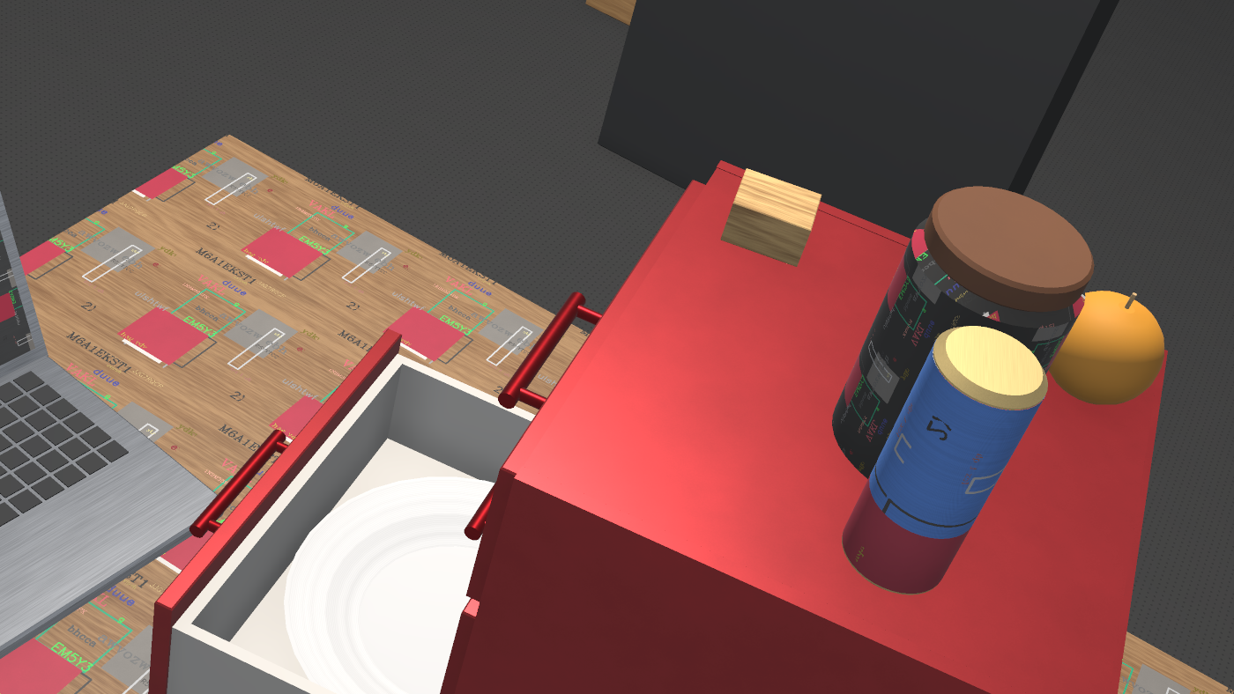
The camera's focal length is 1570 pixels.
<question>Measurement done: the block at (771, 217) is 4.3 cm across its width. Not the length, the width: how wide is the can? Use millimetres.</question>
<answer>Width-wise, the can comes in at 46 mm.</answer>
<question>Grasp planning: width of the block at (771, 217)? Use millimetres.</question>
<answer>For the block at (771, 217), the width is 43 mm.</answer>
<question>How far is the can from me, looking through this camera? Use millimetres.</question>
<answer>In camera coordinates, the can has a depth of 621 mm.</answer>
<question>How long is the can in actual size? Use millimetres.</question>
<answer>Along its longest axis, the can measures 123 mm.</answer>
